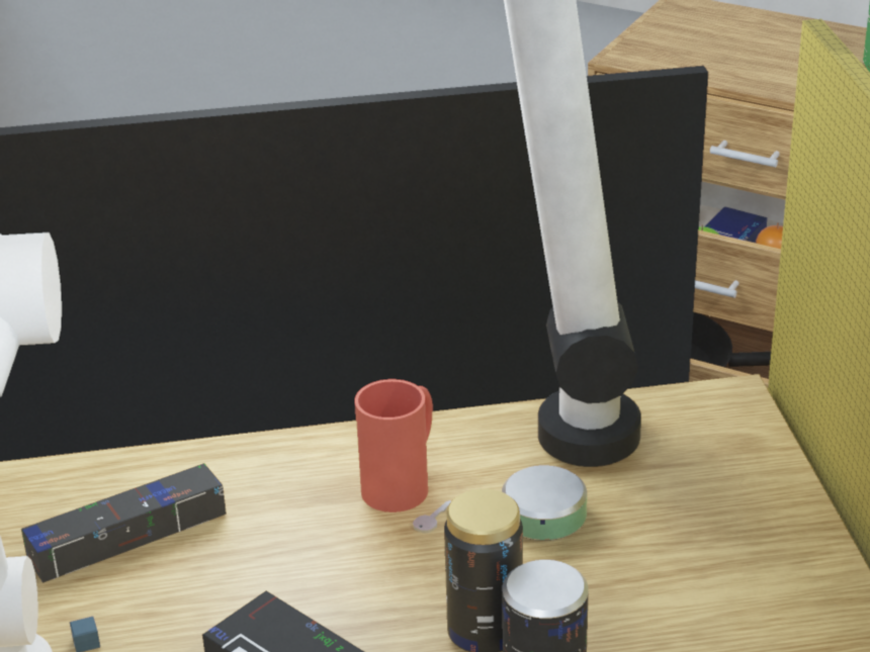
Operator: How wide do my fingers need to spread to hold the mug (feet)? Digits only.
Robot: 0.2
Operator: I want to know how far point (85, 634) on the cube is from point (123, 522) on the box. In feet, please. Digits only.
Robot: 0.5
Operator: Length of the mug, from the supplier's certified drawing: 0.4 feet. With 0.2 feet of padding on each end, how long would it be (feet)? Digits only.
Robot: 0.8
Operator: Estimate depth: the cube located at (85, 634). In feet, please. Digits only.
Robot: 4.8
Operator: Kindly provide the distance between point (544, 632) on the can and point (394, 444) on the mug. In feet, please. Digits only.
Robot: 0.9
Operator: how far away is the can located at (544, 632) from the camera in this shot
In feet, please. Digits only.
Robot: 4.5
